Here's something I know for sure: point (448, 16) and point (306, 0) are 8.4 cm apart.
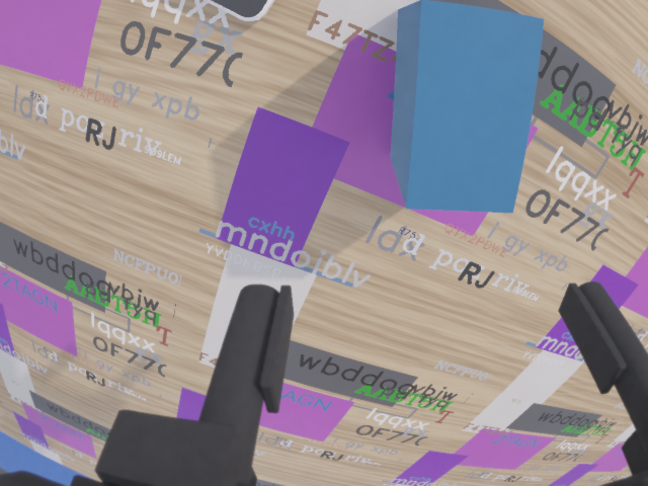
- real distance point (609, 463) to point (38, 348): 73.5 cm
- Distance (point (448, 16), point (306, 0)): 8.4 cm
